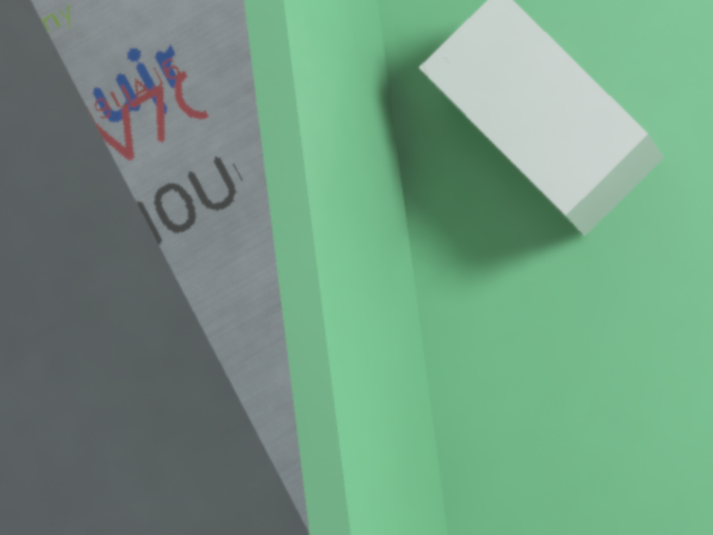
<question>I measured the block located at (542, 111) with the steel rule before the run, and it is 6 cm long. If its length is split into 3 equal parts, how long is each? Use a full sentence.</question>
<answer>Going by the figure you gave, it's 2 cm.</answer>
